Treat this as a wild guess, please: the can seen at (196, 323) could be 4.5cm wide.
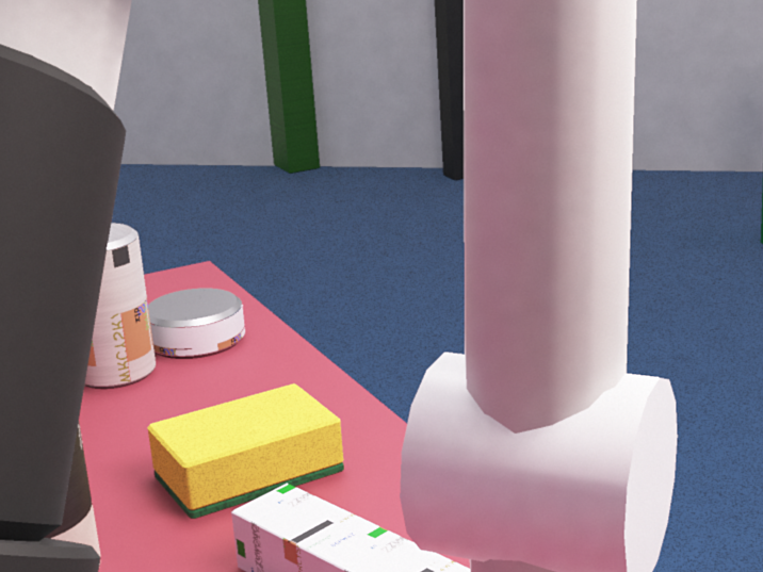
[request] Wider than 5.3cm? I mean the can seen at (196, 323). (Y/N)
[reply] Y.
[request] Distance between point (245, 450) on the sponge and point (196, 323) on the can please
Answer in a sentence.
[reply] I'd say 25.7cm.
